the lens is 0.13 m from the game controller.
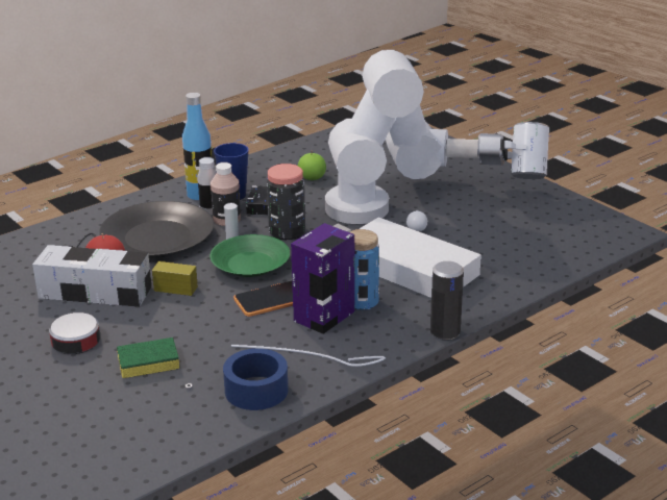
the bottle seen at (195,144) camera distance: 2.35 m
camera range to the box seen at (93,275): 2.02 m
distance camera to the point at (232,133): 4.9 m
